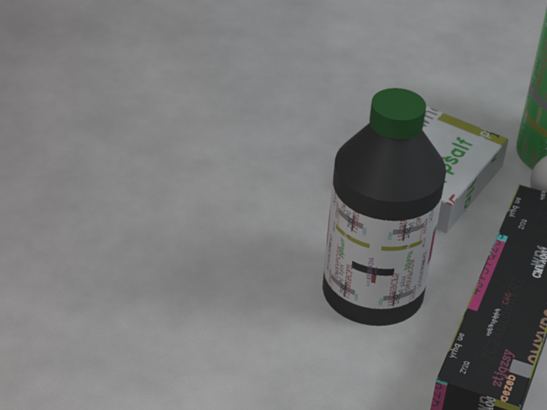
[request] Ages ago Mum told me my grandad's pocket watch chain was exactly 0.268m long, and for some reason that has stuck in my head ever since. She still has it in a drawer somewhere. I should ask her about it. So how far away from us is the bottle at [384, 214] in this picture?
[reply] 0.678m
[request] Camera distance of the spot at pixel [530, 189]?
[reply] 0.786m
